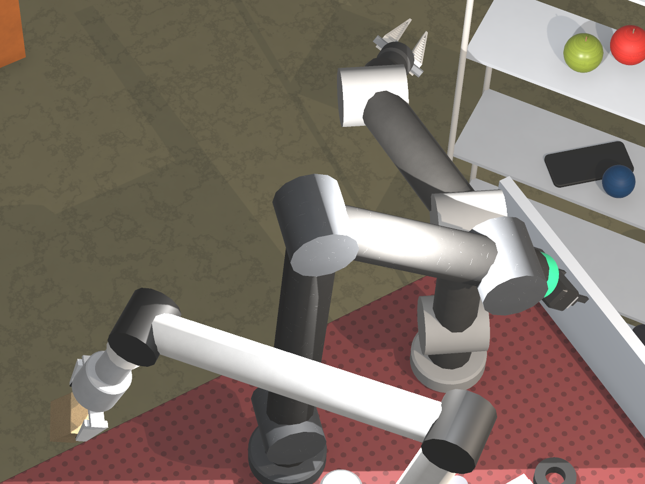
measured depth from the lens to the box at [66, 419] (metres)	3.04
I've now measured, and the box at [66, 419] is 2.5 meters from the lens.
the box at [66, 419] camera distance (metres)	2.5
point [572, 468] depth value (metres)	2.76
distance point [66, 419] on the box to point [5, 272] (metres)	1.33
